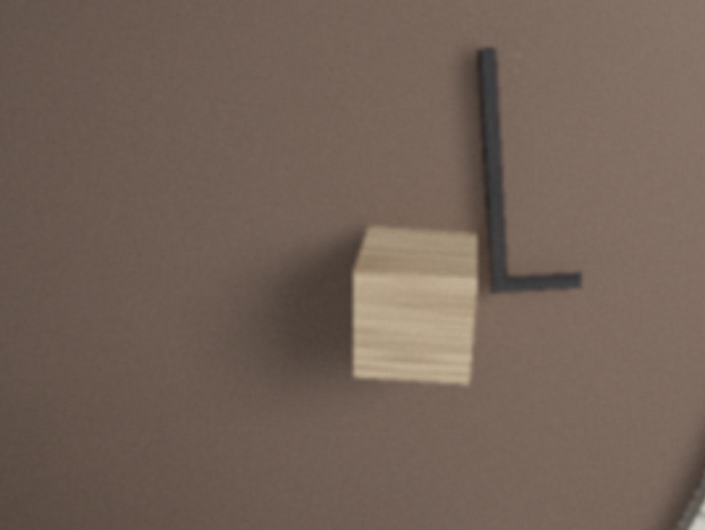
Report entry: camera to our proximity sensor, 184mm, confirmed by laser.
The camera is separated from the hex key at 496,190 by 242mm.
